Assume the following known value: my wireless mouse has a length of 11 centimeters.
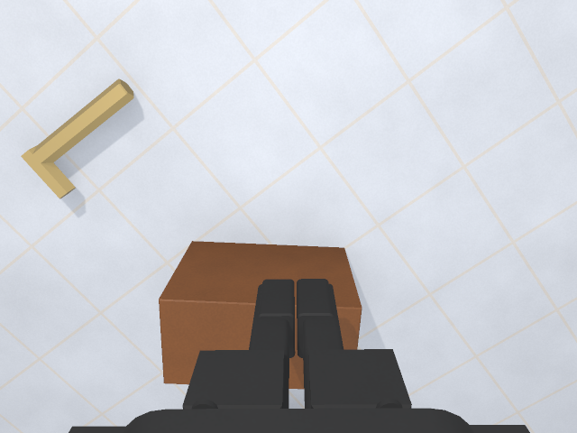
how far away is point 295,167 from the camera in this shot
19.8 centimeters
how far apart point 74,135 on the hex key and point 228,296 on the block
9.8 centimeters
